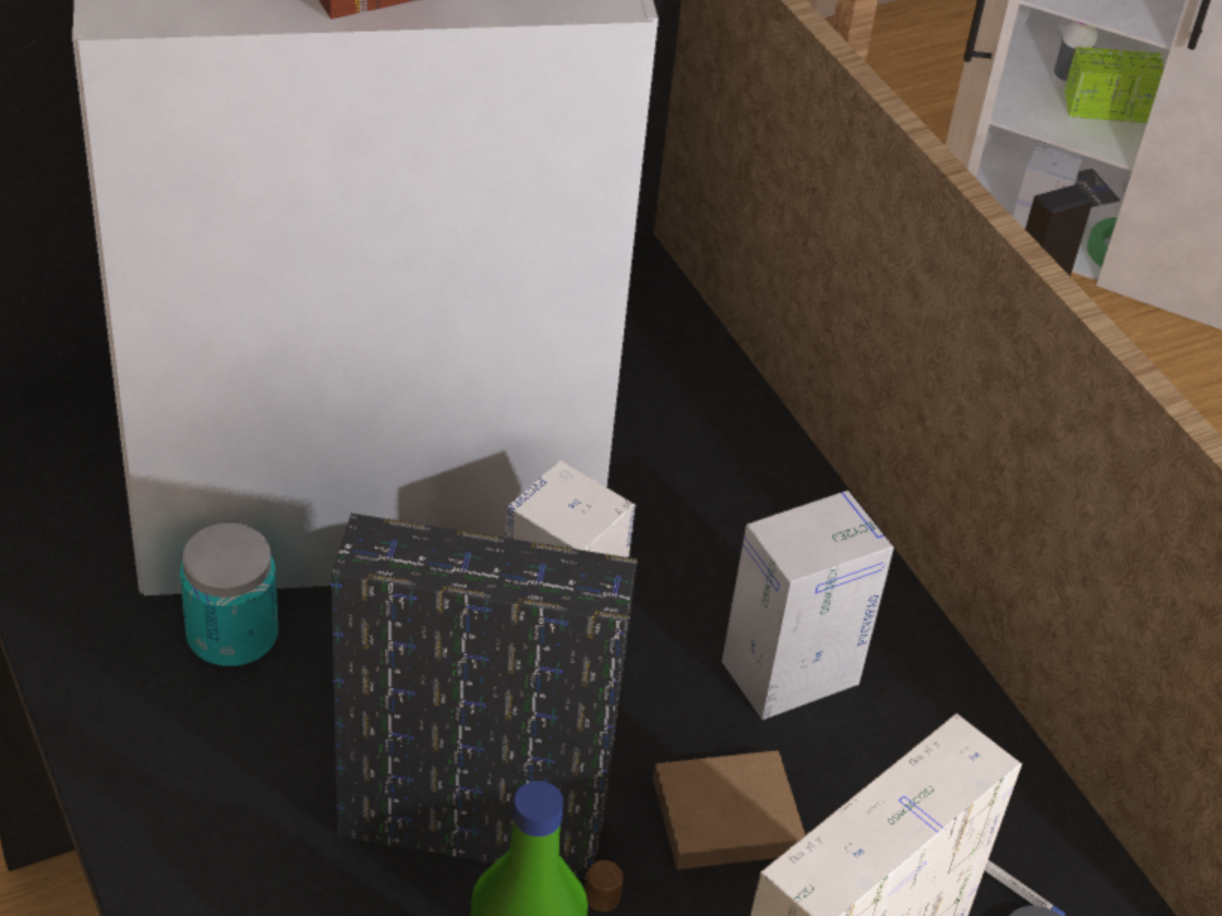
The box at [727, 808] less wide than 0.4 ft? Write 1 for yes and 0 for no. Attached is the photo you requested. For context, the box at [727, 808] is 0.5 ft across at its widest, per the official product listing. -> 0
